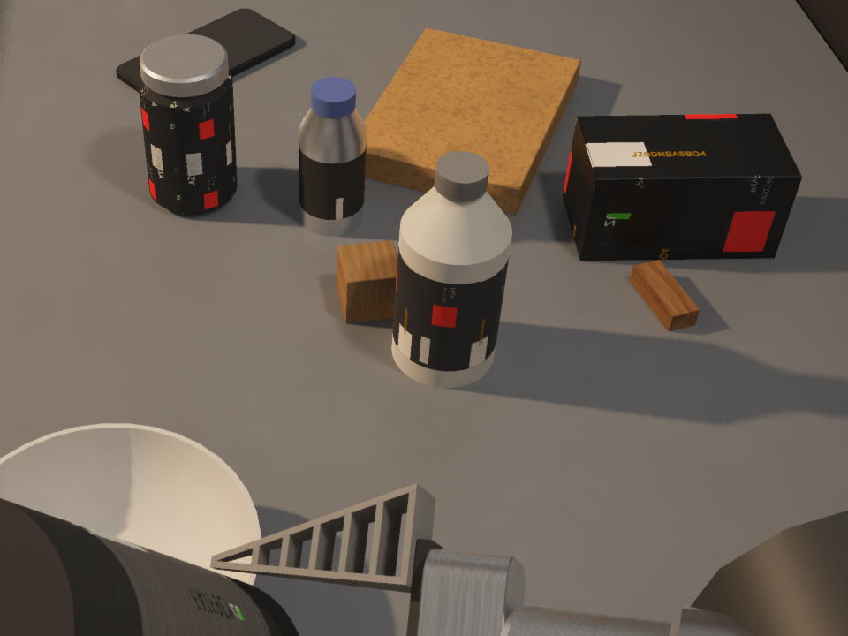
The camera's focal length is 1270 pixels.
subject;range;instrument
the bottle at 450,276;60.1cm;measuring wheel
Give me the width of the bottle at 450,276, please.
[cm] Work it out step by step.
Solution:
Distance from the camera = 60.1 cm (from the question)
Opposite edges: (397, 264), (506, 274)
Size in the image = sqrt((506 - 397)**2 + (274 - 264)**2) = 109 px
Physical size = distance from the camera * size in the image / focal length = 60.1 * 109 / 1270 = 5.2 cm
